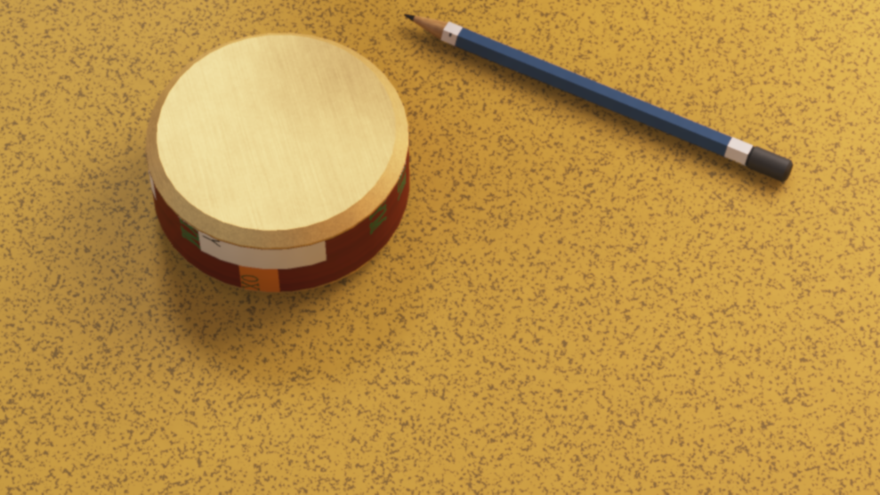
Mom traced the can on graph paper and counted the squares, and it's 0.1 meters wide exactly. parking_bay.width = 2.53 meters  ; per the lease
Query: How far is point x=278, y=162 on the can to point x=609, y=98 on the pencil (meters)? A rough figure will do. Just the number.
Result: 0.14
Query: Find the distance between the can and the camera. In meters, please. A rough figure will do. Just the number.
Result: 1.02
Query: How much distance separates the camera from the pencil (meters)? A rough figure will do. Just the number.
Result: 1.07
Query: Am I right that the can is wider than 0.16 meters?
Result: no
